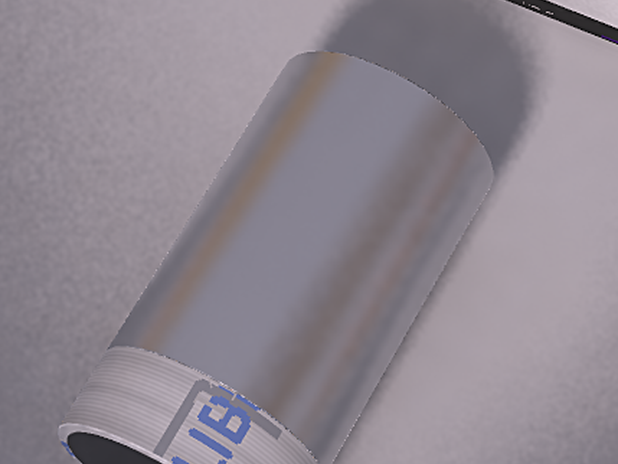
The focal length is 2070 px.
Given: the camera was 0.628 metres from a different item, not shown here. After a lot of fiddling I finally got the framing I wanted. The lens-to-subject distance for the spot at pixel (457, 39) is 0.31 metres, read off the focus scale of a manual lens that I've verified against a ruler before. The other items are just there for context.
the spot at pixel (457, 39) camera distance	0.31 metres
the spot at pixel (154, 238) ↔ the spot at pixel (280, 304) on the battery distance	0.043 metres
